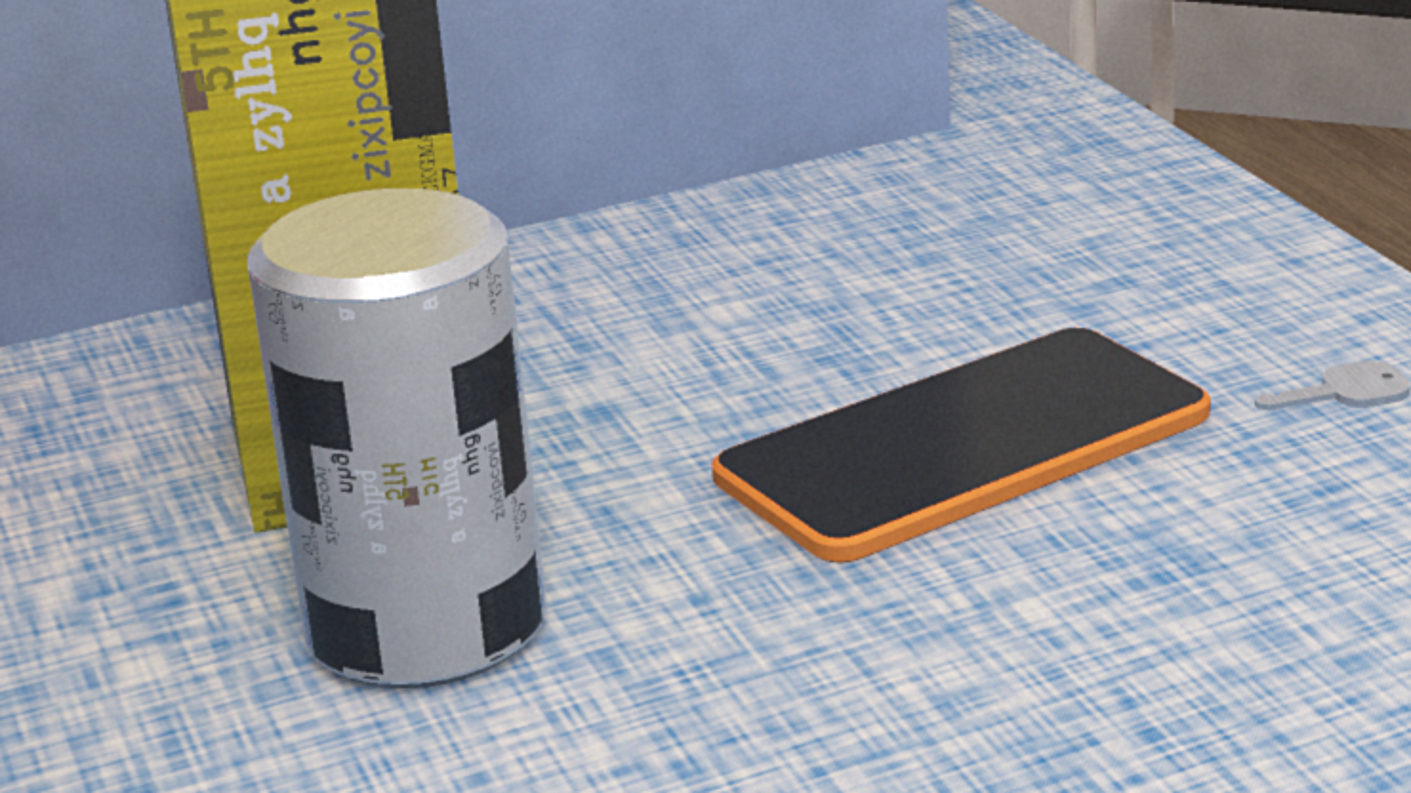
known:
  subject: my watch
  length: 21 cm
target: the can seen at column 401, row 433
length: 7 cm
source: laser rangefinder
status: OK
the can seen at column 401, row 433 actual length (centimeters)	7
